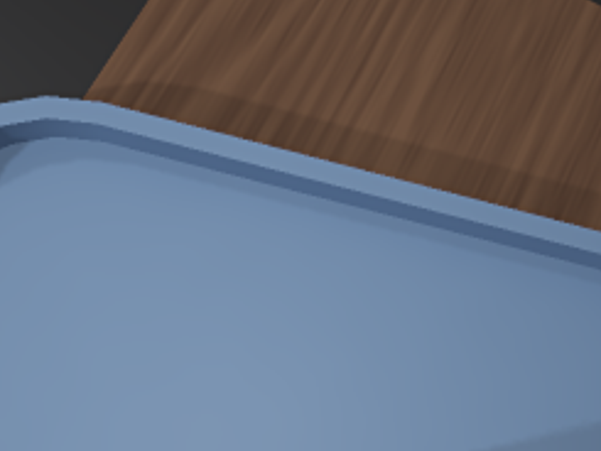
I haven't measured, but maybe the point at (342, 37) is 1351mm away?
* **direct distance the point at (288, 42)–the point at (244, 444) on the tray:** 146mm
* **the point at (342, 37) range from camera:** 262mm
